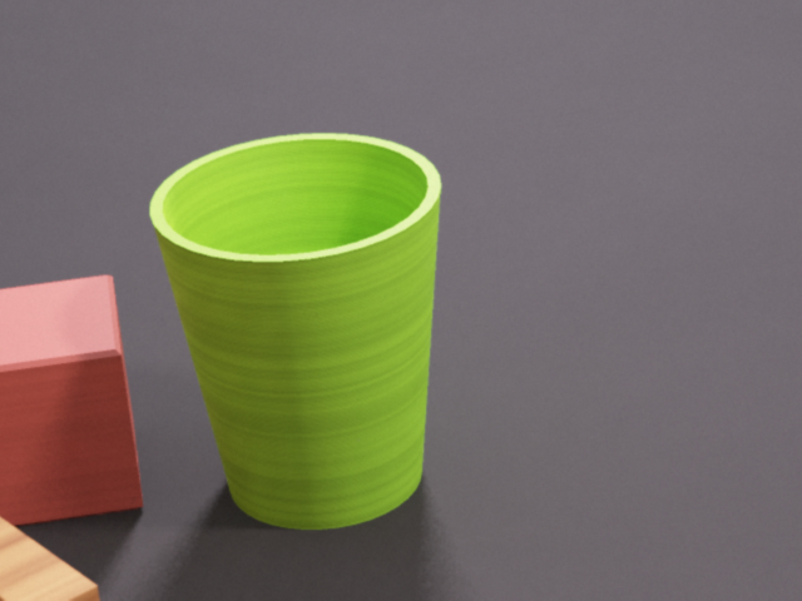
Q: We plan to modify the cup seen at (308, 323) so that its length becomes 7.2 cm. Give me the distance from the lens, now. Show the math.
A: Real size ≈ 10.0 cm
Edges: (277, 137), (386, 513)
Size in pixels = √((386 − 277)² + (513 − 137)²) = 391 px
Focal length ≈ 2670 px
Distance = focal length × real size / size in pixels = 2670 × 10.0 / 391 = 68.3 cm
